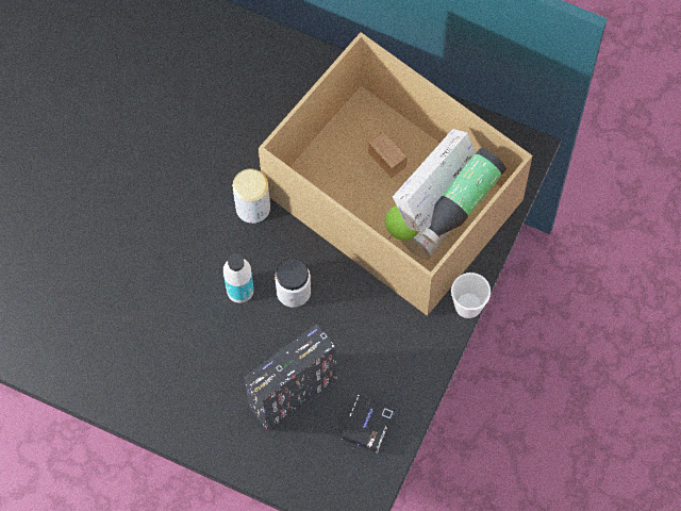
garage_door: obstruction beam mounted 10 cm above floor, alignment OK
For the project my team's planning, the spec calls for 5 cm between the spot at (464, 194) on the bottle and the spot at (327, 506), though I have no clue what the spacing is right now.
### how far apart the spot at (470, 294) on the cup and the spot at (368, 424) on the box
32 cm.

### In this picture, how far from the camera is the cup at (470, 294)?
385 cm.

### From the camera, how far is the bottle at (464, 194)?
370 cm.

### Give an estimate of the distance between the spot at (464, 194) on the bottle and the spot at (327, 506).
62 cm.

